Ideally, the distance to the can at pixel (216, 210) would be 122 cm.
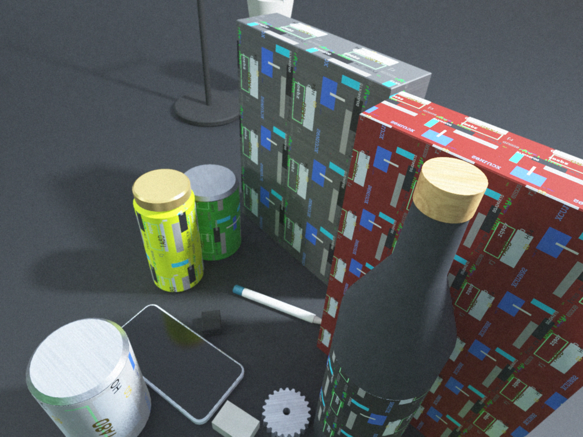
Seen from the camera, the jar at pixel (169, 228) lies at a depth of 42 cm.
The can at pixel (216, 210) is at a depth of 48 cm.
